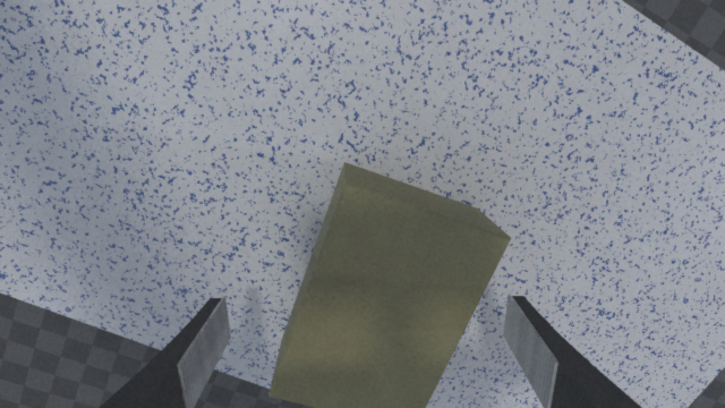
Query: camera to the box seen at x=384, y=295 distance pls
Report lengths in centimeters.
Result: ~13 cm
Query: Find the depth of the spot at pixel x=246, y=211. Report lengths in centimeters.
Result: ~15 cm
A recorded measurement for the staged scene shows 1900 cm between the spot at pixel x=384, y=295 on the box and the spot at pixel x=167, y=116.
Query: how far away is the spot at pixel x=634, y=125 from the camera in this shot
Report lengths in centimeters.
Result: ~15 cm
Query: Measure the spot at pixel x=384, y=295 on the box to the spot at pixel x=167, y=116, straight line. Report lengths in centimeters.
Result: About 10 cm, going by the photo. Is 1900 cm a typo?
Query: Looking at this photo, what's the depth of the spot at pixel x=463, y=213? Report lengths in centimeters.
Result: ~13 cm
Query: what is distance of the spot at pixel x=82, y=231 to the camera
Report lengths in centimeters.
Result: ~15 cm
